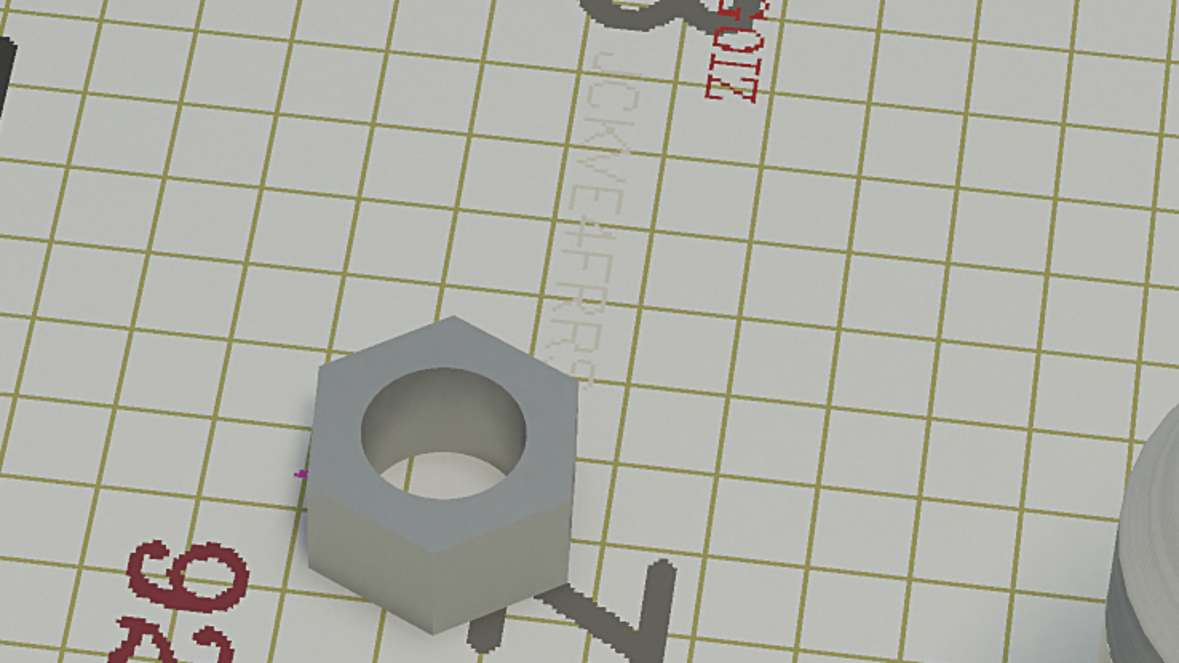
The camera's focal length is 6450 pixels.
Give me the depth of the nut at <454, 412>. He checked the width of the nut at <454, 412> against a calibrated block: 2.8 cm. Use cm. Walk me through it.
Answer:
Physical span = 2.8 cm (your figure)
Edges: (308, 465), (574, 484)
Span in the image = √((574 − 308)² + (484 − 465)²) = 267 px
Depth = focal length × physical span ÷ span in the image = 6450 × 2.8 ÷ 267 = 67.6 cm
